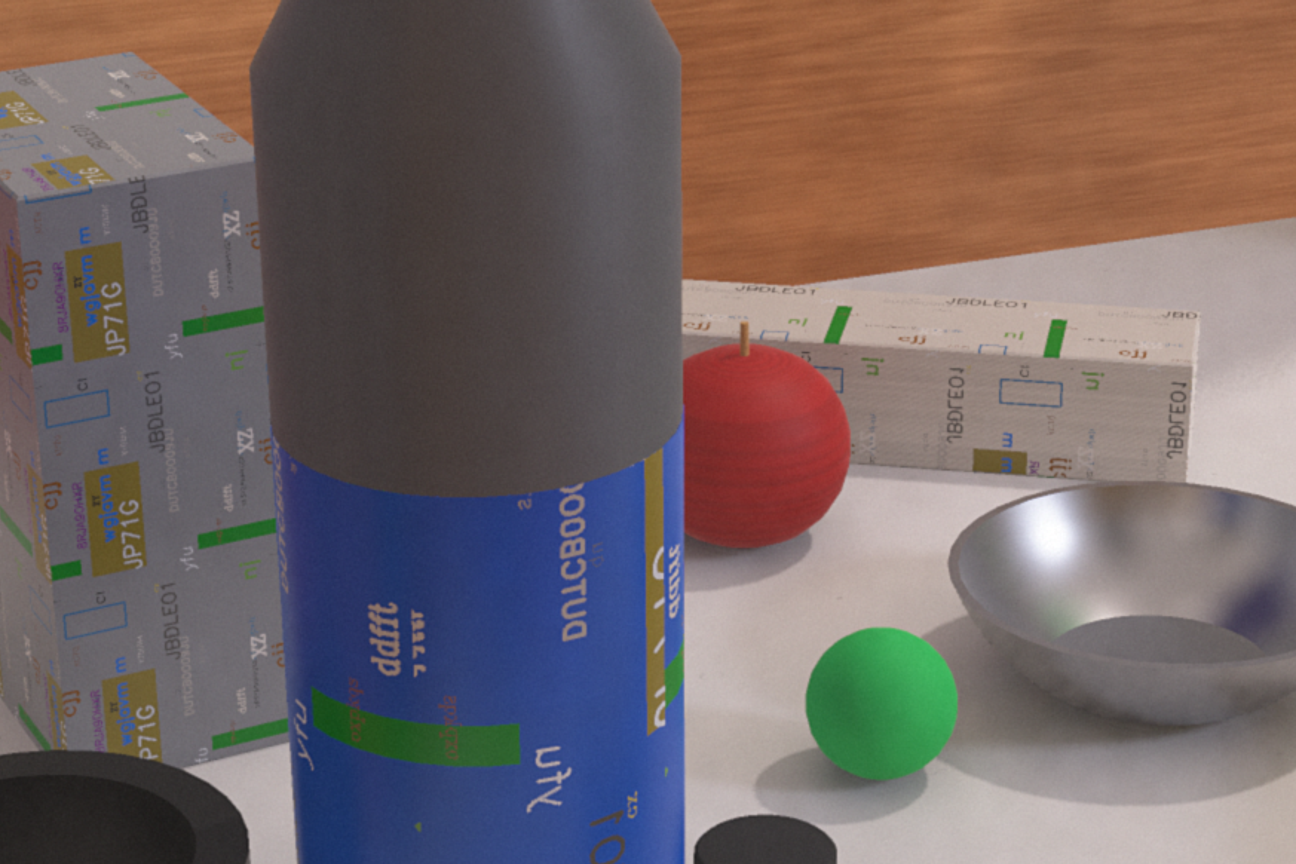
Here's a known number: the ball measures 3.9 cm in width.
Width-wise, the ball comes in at 3.9 cm.
